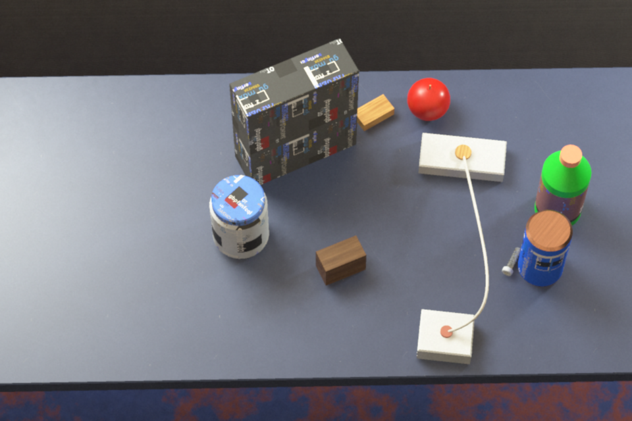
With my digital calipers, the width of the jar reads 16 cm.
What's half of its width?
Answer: 8 cm
